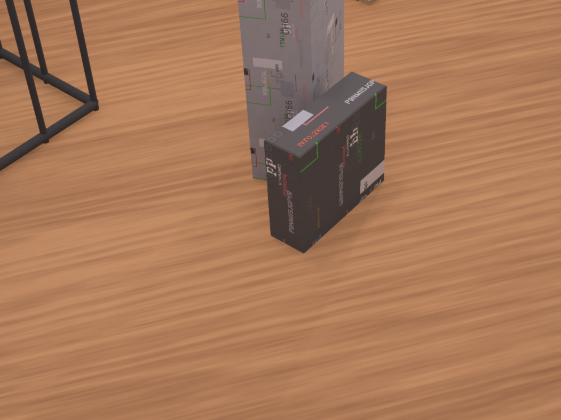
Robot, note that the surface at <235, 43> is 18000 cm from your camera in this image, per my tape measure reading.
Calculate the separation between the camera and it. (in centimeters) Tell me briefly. About 79 cm, going by the photo. Is 18000 cm a typo?
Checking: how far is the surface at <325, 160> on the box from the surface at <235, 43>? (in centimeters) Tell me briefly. They're about 23 cm apart.
